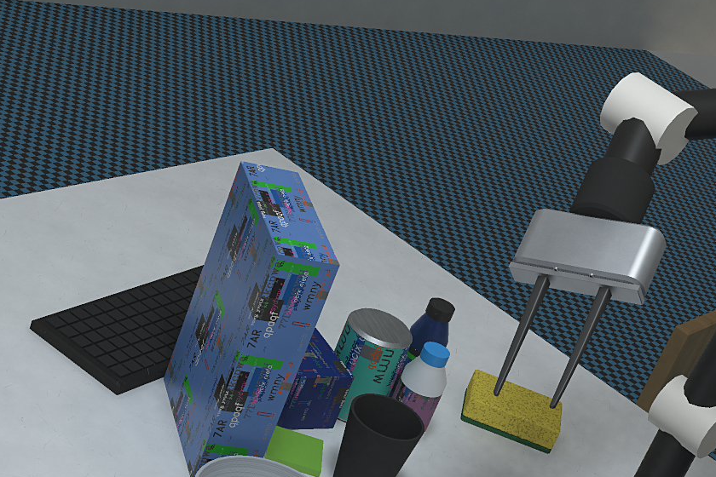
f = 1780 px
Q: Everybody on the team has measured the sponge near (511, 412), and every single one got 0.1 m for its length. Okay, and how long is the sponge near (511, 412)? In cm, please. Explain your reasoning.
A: Real size = 10.0 cm (your figure)
There's nothing to calculate: the length is 10.0 cm.
